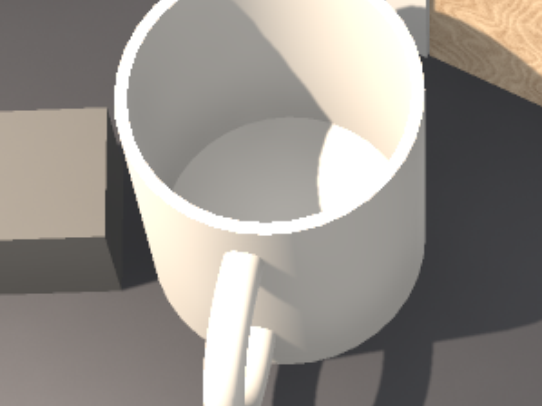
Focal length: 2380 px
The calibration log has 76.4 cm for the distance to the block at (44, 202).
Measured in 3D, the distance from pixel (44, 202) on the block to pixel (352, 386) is 11.8 cm.
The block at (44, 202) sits 76.4 cm from the camera.
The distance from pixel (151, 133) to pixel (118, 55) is 8.5 cm.
